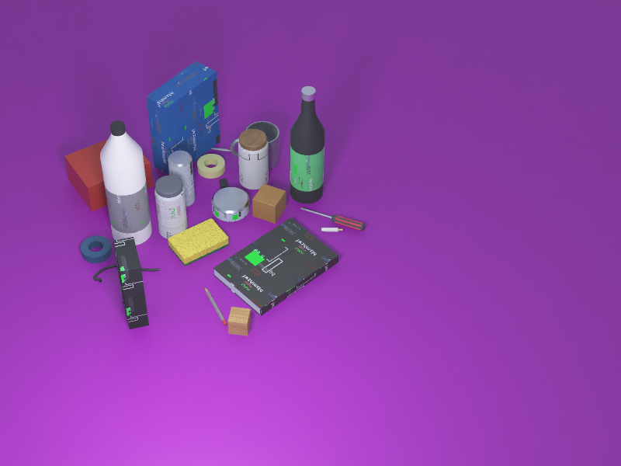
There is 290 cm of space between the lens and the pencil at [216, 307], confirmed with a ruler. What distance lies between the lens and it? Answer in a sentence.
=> The camera is 290 cm from the pencil at [216, 307].
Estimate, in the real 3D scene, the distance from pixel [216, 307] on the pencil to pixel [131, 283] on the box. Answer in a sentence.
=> It comes to 26 cm.
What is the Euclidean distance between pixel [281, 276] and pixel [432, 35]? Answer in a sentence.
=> I get 118 cm.
